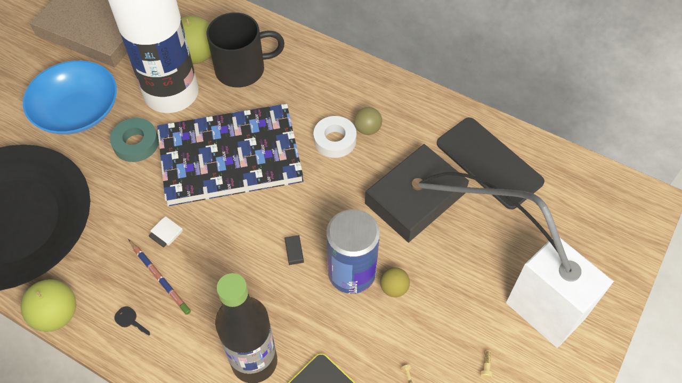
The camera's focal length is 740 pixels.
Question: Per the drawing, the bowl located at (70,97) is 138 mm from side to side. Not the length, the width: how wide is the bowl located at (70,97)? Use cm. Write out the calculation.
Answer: True size = 13.8 cm (from the question)
Answer: 13.8 cm
